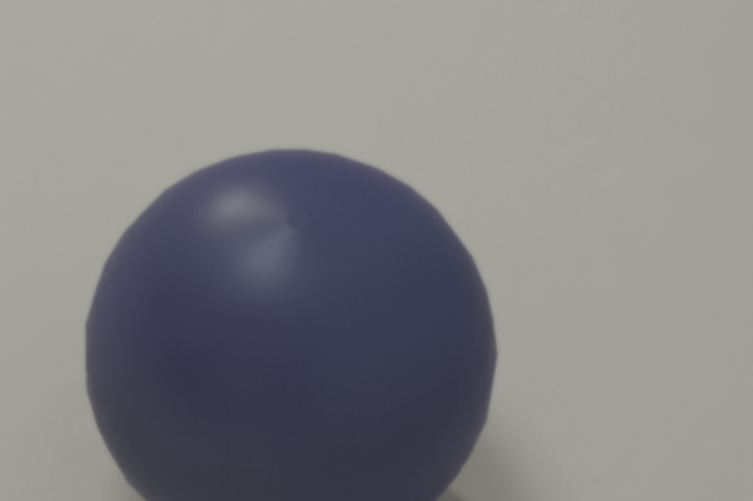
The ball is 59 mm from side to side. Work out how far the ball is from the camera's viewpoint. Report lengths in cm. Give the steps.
True size = 5.9 cm (your figure)
Opposite edges: (146, 500), (437, 209)
Size in the image = sqrt((437 - 146)**2 + (500 - 209)**2) = 412 px
Focal length ~ 2730 px
Depth = focal length * true size / size in the image = 2730 * 5.9 / 412 = 39.1 cm
